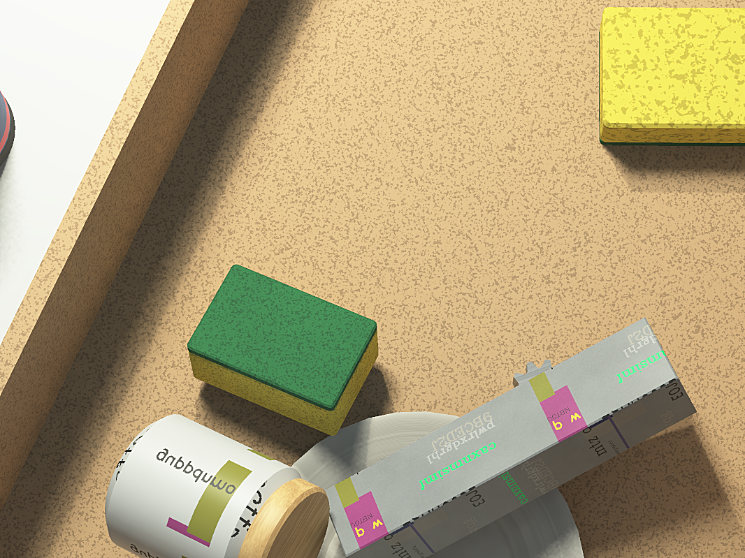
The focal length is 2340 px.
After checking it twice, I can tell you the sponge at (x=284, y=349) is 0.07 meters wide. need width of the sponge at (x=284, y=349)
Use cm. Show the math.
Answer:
Actual size ~ 7.0 cm (given)
No estimate is needed, so the answer is 7.0 cm.
